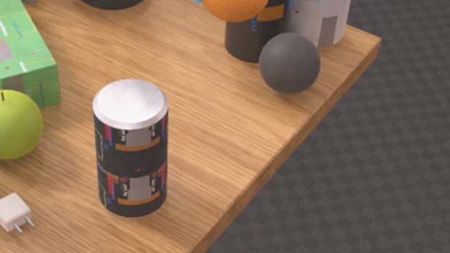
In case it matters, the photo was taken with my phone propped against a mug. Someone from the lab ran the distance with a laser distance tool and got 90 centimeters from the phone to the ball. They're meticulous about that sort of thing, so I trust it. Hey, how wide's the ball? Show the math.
Distance ~ 90.0 cm (as stated)
Opposite edges: (259, 63), (320, 63)
Apparent span = 320 - 259 = 61 px
Focal length ~ 850 px
True span = distance * apparent span / focal length = 90.0 * 61 / 850 = 6.5 cm
